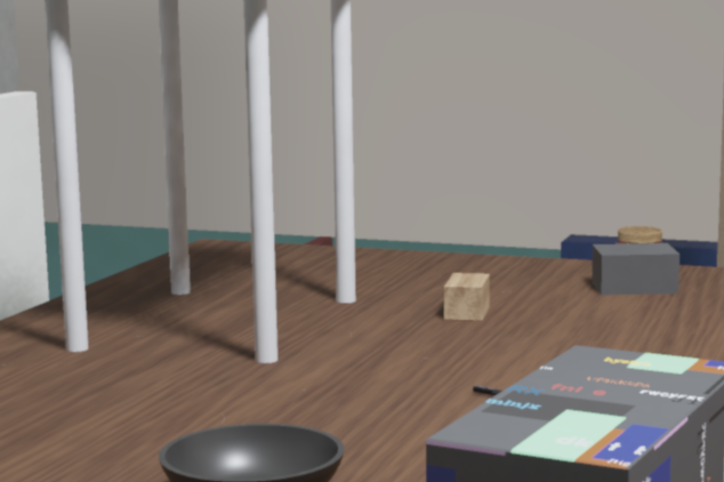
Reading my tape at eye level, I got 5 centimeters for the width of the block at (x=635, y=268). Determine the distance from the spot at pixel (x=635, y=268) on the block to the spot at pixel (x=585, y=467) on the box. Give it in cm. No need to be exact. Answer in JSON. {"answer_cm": 71}
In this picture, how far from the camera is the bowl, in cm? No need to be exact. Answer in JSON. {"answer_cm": 98}
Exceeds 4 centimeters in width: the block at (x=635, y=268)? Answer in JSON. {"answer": true}
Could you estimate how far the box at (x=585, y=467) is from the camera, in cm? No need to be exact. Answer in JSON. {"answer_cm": 80}
